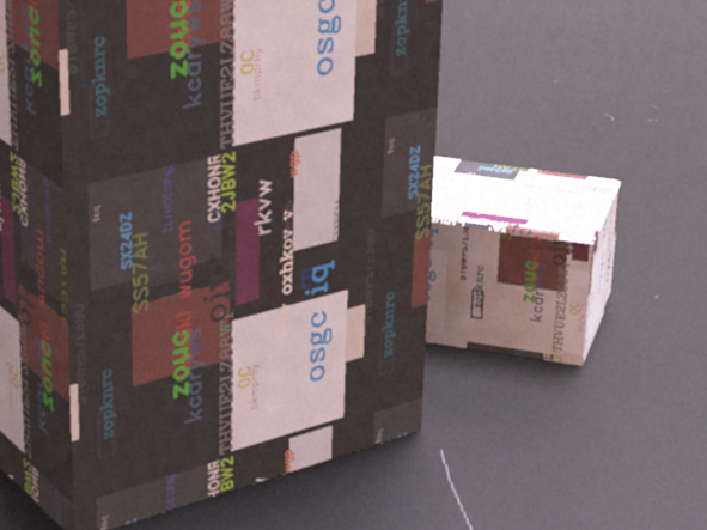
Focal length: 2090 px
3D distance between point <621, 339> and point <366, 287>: 11 cm
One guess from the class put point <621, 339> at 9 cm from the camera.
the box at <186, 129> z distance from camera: 47 cm
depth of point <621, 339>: 60 cm
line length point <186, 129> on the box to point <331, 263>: 6 cm
